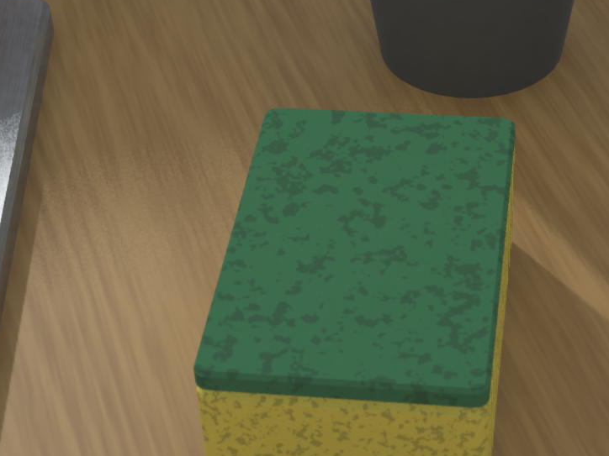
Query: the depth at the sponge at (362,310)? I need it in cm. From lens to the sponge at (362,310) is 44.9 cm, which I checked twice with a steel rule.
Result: 44.9 cm
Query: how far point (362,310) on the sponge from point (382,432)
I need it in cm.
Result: 3.3 cm
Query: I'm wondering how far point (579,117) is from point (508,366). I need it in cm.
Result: 12.6 cm
